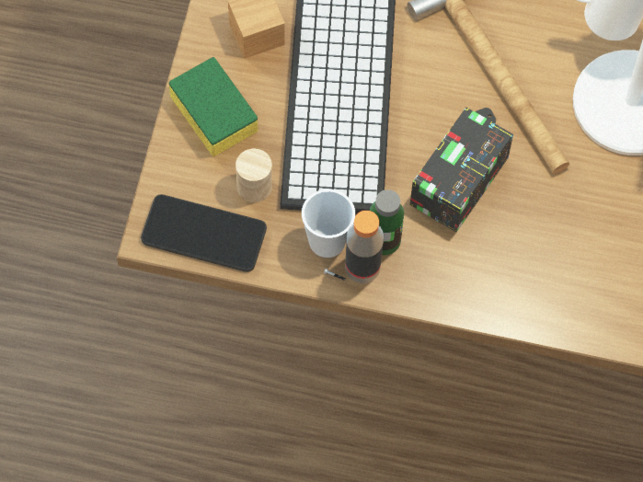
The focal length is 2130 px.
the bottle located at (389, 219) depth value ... 8 ft
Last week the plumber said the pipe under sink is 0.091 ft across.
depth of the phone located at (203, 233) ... 9 ft
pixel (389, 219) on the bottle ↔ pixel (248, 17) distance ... 1 ft
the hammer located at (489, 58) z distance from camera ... 9 ft
